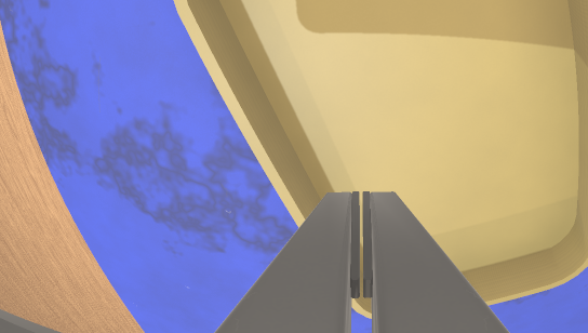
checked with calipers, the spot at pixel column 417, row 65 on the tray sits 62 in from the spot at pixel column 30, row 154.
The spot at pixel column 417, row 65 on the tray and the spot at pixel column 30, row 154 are 62 in apart.
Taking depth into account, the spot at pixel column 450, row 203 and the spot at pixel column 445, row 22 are 4.2 in apart.
